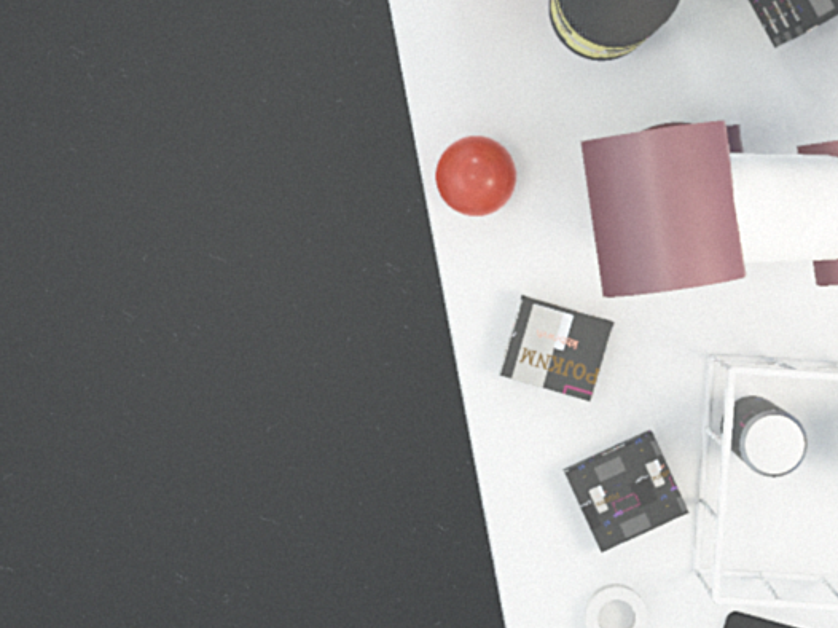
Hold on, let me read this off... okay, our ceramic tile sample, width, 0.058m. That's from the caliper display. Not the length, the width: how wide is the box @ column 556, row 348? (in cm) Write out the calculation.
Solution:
Distance from the camera ≈ 178.0 cm
Edge pixels: (511, 335), (601, 361)
Size in pixels = sqrt((601 - 511)^2 + (361 - 335)^2) = 94 px
Focal length ≈ 2170 px
Actual size = distance from the camera * size in pixels / focal length = 178.0 * 94 / 2170 = 7.7 cm
